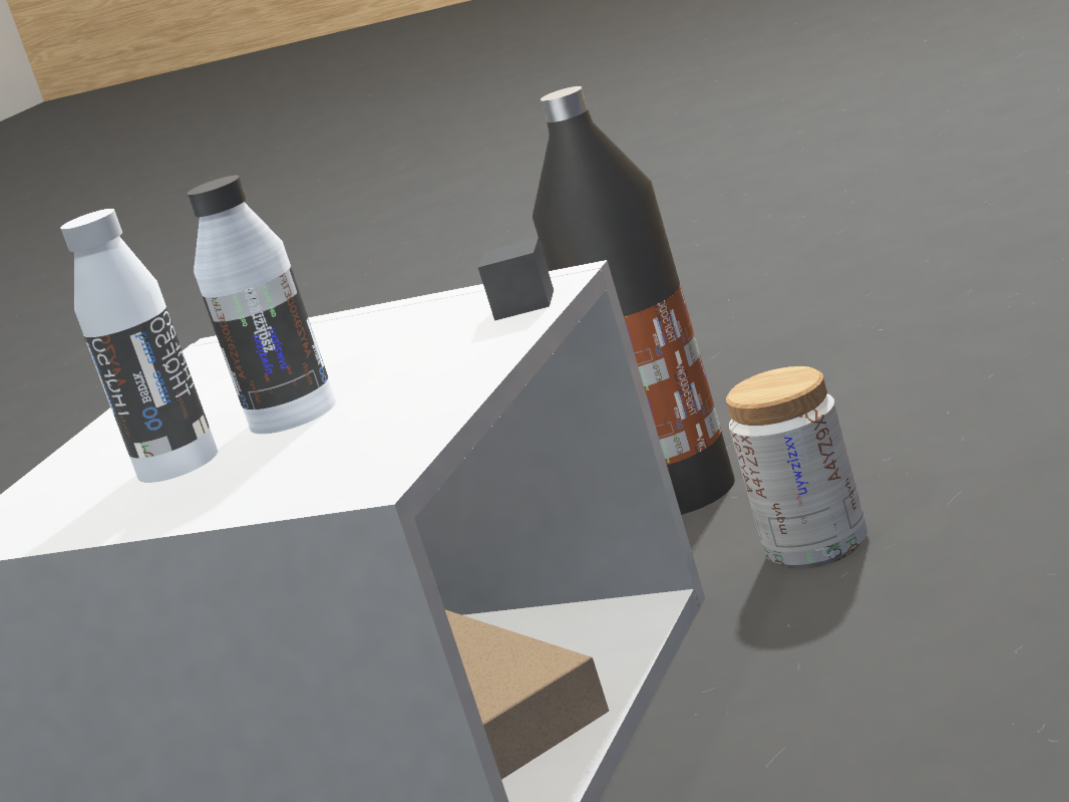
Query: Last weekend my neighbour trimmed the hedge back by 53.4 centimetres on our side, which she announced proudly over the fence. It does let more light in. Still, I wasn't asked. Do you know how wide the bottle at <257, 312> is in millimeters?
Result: about 51 millimetres
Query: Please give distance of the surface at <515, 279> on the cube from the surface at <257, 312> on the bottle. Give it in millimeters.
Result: about 172 millimetres
